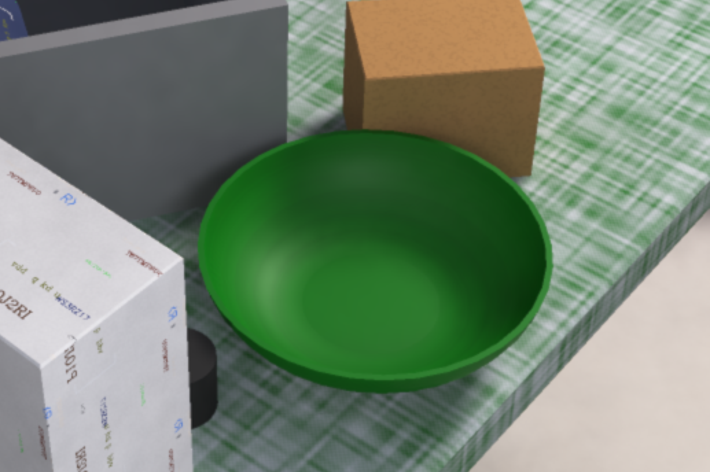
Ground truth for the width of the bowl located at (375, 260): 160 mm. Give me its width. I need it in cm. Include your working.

Physical size = 16.0 cm, as given
Answer: 16.0 cm
